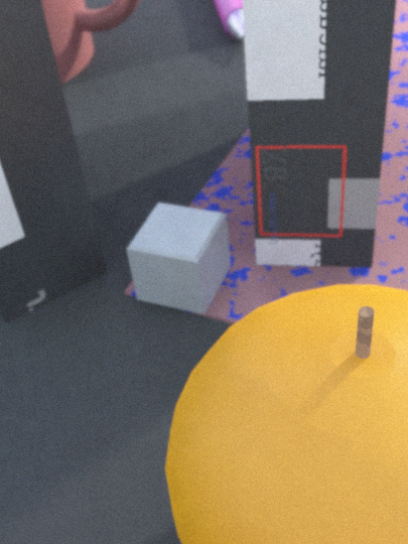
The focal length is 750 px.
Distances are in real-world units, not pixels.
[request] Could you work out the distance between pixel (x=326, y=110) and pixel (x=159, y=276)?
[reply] 6.9 cm
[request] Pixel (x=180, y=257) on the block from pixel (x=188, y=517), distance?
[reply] 10.2 cm
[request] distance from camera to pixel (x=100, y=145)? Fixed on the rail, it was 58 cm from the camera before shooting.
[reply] 58 cm
